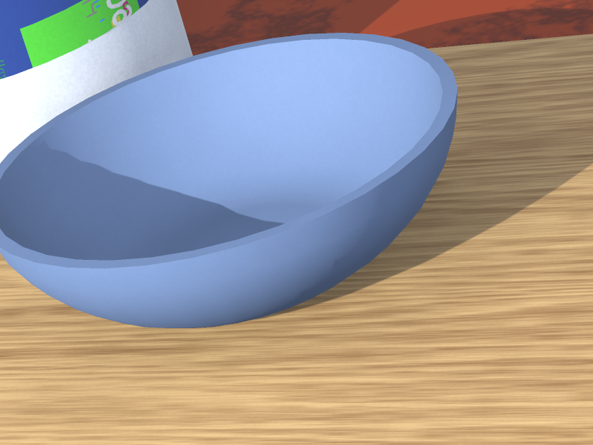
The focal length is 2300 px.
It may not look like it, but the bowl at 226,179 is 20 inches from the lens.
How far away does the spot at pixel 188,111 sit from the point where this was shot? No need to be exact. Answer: 20 inches
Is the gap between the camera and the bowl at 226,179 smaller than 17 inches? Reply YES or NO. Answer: NO
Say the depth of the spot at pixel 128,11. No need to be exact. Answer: 20 inches
